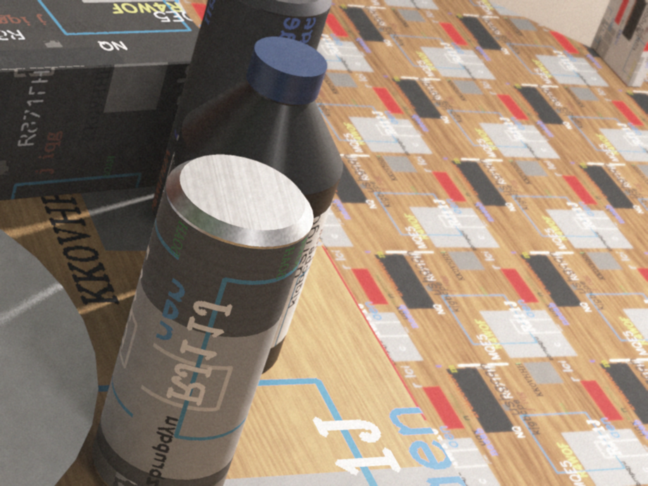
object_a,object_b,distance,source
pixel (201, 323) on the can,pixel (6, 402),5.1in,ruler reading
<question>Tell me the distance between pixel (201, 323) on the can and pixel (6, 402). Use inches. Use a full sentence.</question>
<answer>The vector from pixel (201, 323) on the can to pixel (6, 402) has a length of 5.1in.</answer>
